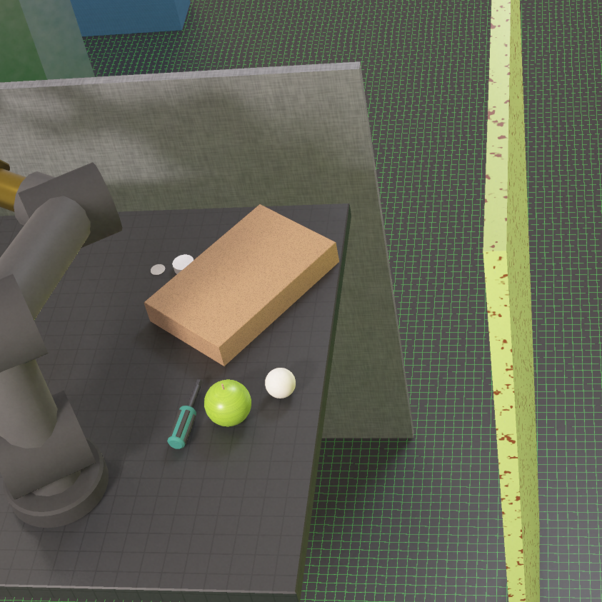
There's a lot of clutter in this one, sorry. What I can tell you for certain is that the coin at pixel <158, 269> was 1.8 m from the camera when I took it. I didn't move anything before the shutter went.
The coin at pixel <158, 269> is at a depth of 1.8 m.
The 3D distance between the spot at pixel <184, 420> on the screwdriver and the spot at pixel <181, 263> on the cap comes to 0.29 m.
